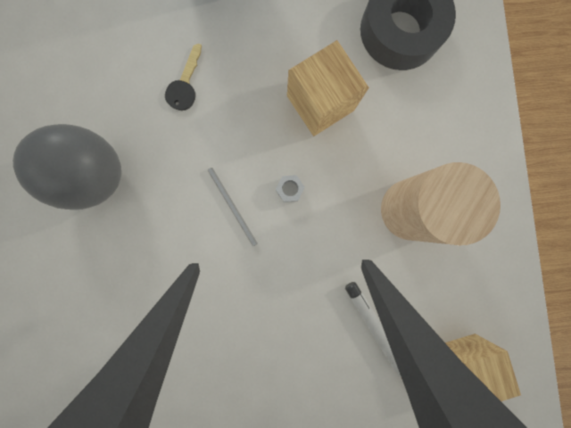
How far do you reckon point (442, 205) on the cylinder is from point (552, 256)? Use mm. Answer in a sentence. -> A string stretched from point (442, 205) on the cylinder to point (552, 256) would measure 1249 millimetres.
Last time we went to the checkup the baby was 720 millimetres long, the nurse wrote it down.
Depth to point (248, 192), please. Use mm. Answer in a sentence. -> Point (248, 192) is at a depth of 213 millimetres.
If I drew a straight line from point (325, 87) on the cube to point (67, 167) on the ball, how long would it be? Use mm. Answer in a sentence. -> The segment joining point (325, 87) on the cube and point (67, 167) on the ball has a length of 166 millimetres.
